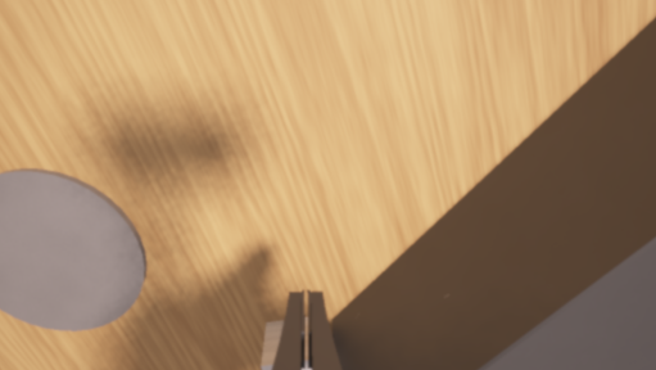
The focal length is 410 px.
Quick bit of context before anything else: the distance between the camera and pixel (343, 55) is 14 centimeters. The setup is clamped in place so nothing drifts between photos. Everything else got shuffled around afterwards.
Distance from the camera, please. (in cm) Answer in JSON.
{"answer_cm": 14}
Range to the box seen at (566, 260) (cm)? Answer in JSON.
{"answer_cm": 10.9}
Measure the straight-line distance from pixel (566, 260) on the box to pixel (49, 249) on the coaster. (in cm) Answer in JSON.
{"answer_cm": 18.3}
